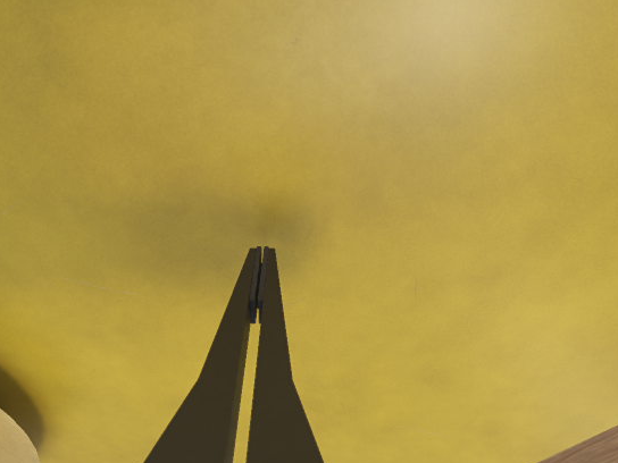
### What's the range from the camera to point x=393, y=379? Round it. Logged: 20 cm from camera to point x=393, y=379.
20 cm

